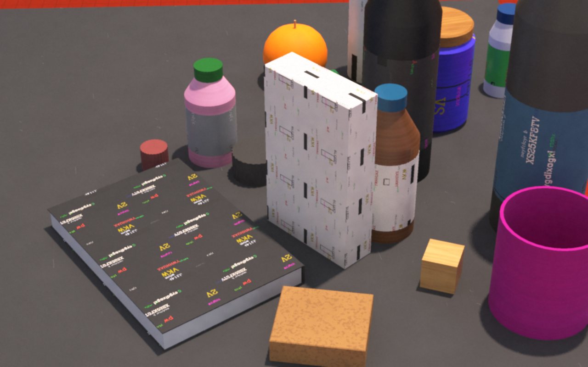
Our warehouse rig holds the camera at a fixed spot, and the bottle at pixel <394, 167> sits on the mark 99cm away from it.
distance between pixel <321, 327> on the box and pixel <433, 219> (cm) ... 21.8
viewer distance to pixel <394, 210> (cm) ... 102
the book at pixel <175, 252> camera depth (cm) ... 99.8
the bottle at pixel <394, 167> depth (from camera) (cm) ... 99
